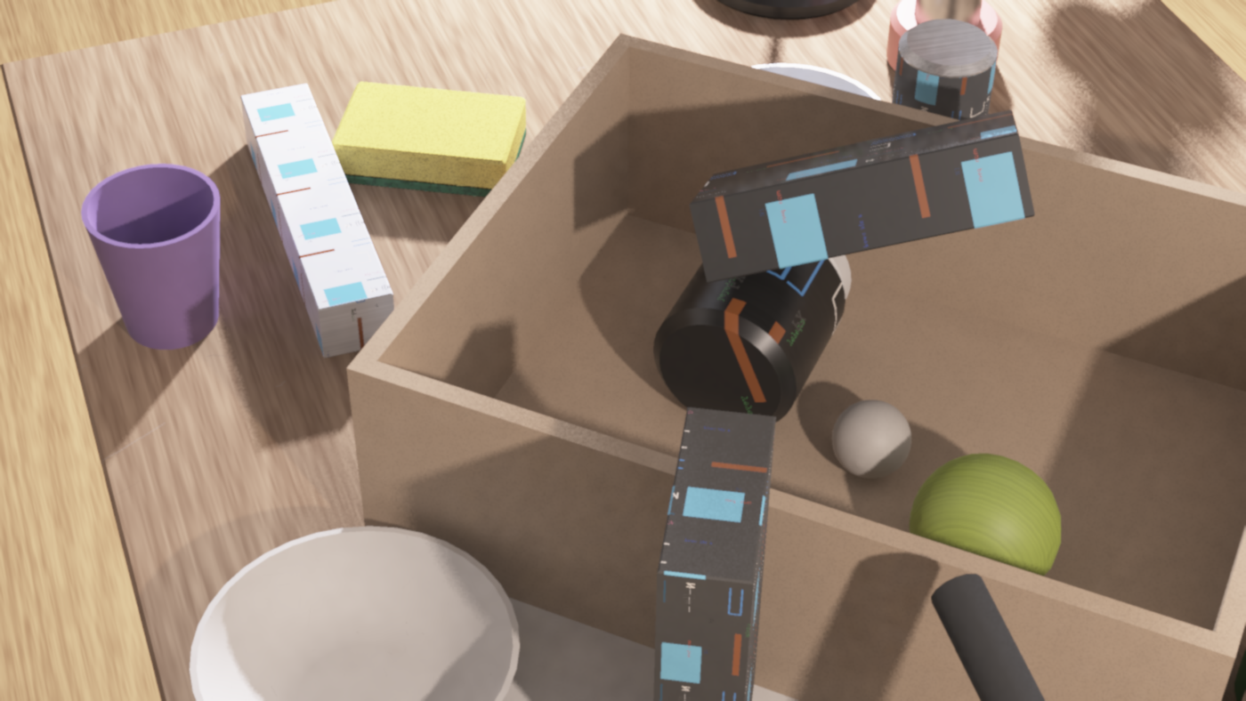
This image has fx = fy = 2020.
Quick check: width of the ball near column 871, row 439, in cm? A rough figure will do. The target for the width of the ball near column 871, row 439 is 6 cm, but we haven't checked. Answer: 4 cm.
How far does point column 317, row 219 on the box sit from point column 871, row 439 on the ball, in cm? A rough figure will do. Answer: 34 cm.
